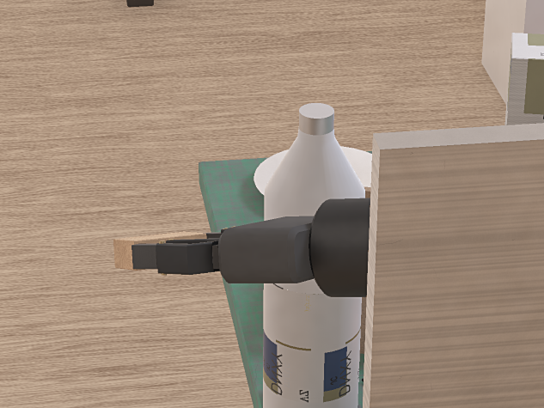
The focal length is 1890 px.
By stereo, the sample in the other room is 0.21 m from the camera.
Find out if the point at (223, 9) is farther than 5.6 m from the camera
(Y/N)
N
